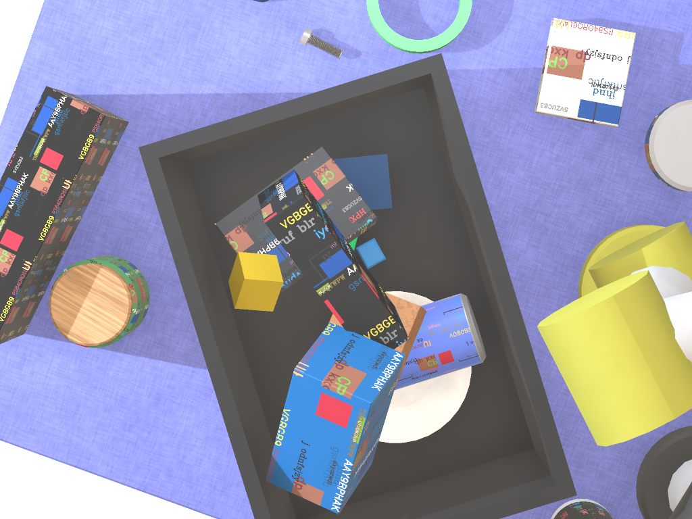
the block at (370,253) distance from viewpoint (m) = 1.73
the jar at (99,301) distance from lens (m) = 1.64
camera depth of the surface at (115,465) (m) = 1.76
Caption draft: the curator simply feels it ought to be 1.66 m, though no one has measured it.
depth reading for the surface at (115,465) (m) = 1.76
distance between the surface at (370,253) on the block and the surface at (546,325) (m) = 0.37
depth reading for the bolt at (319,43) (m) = 1.73
